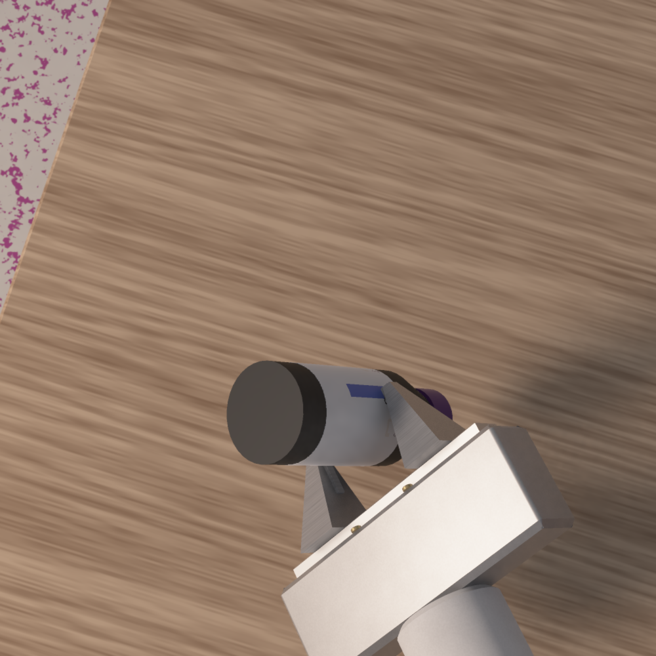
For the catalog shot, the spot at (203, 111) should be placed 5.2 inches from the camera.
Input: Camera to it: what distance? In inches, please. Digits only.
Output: 34.5
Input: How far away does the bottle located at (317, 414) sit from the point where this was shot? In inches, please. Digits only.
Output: 28.1
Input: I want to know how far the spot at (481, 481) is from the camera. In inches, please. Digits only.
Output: 27.6
